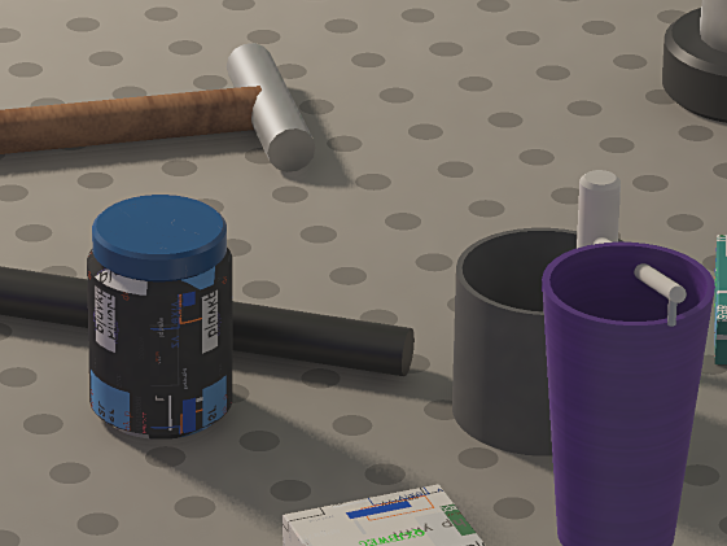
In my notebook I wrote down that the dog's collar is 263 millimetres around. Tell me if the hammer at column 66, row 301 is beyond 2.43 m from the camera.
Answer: no
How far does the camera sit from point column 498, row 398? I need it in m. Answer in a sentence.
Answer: It's roughly 2.01 m from the lens.
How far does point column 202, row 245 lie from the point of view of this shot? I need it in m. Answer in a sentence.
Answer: It's about 1.98 m away.
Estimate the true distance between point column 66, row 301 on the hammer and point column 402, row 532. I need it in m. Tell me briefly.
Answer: Approximately 0.28 m.
